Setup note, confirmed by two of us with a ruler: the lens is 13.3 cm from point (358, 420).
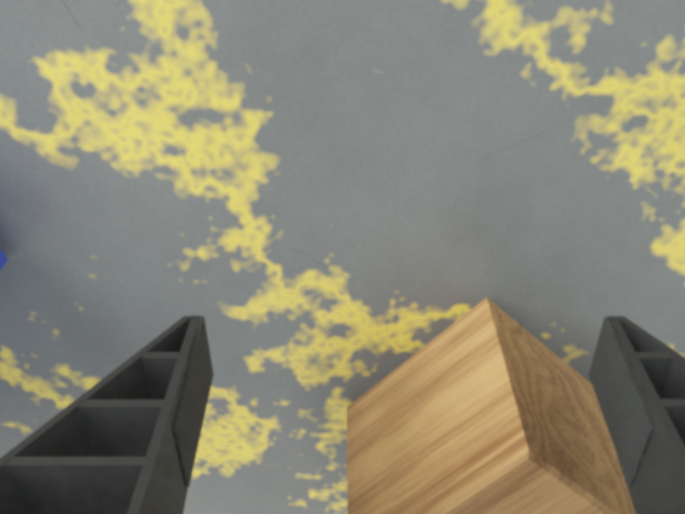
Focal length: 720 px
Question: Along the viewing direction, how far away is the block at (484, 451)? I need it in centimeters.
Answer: 10.2 cm

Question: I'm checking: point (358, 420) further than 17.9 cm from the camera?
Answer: nope

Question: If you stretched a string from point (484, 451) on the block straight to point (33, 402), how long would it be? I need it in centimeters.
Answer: 8.7 cm

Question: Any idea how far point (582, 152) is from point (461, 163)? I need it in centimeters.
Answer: 1.9 cm

